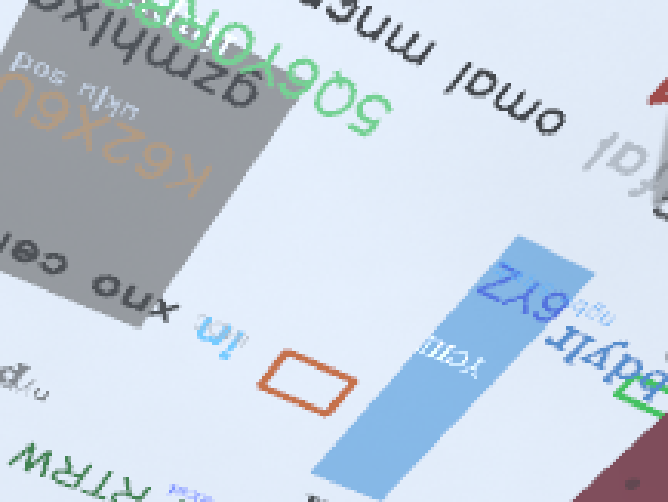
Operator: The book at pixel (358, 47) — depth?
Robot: 13.4 centimetres
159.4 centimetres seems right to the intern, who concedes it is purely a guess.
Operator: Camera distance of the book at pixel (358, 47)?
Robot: 13.4 centimetres
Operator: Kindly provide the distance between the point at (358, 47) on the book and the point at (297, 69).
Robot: 0.8 centimetres
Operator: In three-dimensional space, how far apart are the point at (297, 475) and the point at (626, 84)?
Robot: 8.5 centimetres
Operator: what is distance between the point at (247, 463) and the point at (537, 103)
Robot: 7.8 centimetres
